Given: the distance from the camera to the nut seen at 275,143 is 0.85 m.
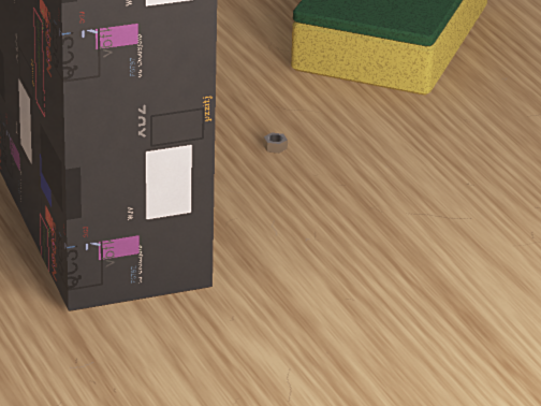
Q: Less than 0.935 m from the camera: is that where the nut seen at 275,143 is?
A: Yes
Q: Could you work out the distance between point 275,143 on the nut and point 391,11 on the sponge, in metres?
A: 0.084 m
